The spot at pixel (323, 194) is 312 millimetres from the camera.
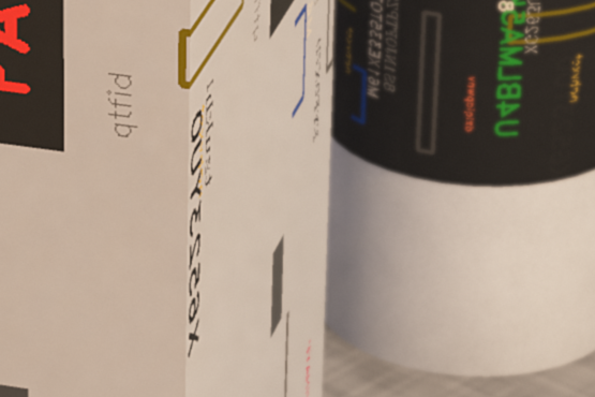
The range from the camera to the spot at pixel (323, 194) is 312 millimetres.
